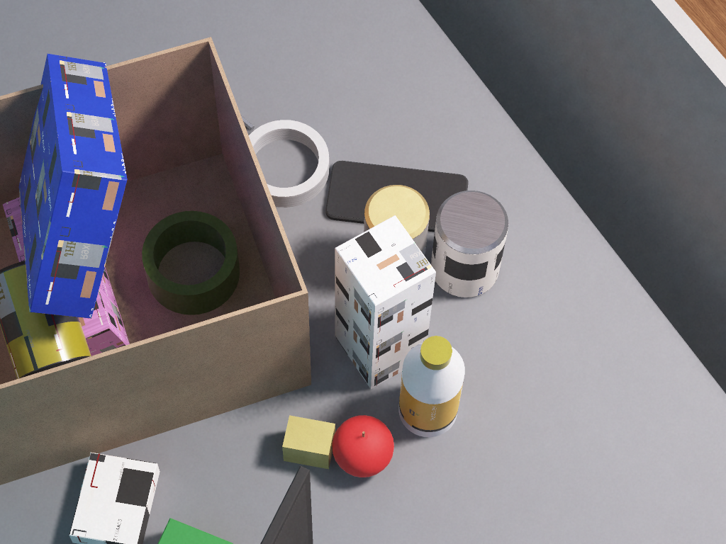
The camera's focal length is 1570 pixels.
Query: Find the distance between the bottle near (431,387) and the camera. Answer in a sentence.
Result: The camera is 5 feet from the bottle near (431,387).
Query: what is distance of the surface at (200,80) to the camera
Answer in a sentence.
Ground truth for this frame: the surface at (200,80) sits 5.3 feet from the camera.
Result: It's 5.3 feet, as stated.
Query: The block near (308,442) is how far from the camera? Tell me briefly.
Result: Depth: 5.1 feet.
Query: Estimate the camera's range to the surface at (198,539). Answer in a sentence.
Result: It's 5 feet away.
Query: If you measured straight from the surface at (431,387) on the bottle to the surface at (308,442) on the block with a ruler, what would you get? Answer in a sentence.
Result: It comes to 0.5 feet.
